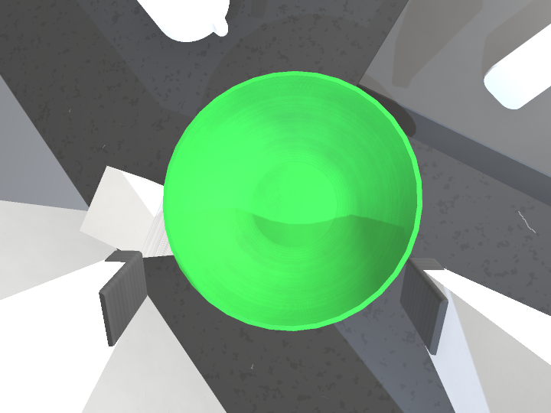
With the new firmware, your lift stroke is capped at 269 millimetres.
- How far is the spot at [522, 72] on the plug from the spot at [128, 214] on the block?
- The distance is about 270 millimetres.
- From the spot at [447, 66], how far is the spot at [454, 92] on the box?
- approx 20 millimetres
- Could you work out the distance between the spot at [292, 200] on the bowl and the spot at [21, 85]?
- Somewhere around 314 millimetres.
